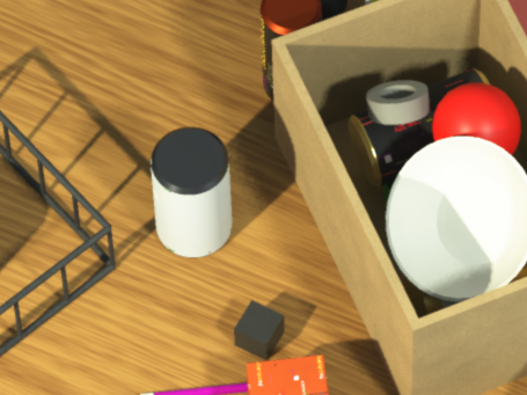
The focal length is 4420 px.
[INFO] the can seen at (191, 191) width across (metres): 0.06
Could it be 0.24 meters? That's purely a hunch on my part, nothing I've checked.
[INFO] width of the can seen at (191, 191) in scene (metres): 0.06
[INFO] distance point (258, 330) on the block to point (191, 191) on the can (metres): 0.14
